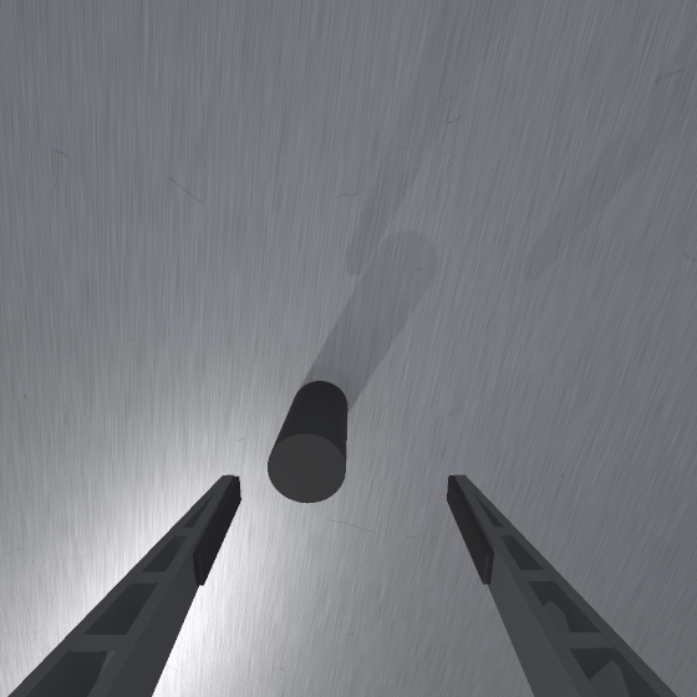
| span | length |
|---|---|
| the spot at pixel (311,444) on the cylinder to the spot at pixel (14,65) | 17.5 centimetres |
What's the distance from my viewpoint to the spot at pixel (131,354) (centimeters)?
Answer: 15.3 cm
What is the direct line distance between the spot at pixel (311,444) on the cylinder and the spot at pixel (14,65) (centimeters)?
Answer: 17.5 cm
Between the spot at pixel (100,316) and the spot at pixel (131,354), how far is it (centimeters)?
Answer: 2 cm
